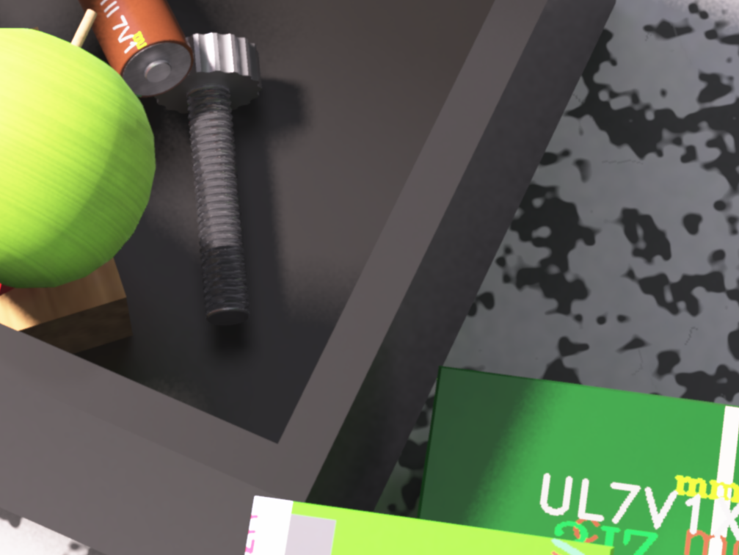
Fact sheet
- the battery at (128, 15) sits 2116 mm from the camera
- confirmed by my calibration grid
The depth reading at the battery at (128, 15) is 2116 mm.
